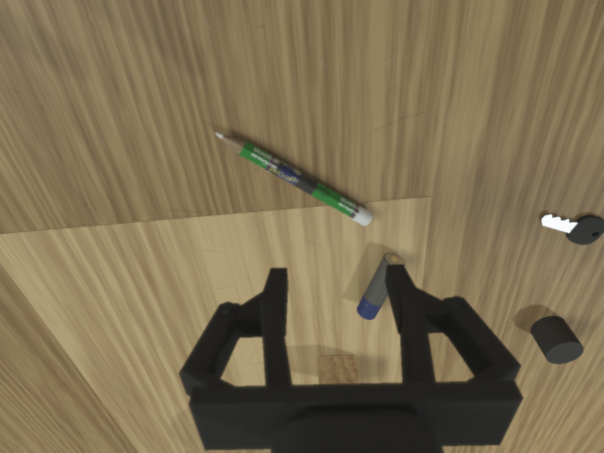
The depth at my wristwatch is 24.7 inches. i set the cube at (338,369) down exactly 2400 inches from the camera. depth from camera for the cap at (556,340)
Around 10.6 inches
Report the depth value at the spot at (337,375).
Around 11.7 inches
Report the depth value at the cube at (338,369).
It looks closer to 11.8 inches, so I'd double-check that 2400 inches.
